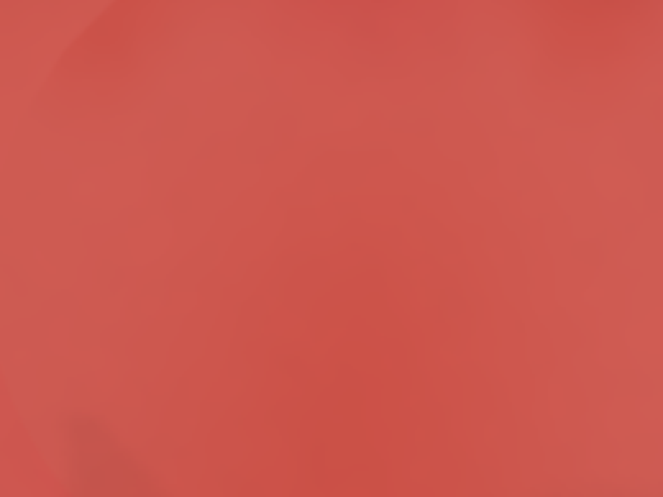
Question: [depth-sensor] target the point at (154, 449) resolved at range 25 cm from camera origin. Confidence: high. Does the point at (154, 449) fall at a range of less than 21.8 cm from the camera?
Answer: no

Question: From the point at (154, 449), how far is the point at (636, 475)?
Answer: 8.5 cm

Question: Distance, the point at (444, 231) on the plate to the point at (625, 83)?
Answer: 3.8 cm

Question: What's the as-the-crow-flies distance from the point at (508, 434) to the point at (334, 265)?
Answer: 4.5 cm

